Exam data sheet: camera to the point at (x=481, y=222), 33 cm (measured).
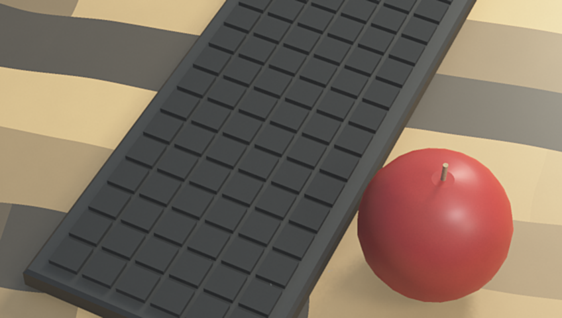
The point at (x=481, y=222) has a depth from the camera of 33 cm.
